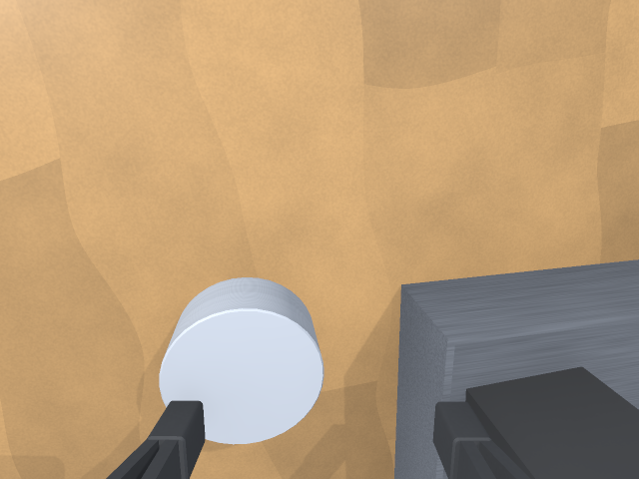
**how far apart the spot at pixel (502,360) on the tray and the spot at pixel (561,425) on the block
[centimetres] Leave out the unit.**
2.7

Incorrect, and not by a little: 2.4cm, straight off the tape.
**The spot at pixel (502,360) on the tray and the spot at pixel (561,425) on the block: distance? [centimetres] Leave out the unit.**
2.4

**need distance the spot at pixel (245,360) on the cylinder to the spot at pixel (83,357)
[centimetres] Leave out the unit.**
5.2

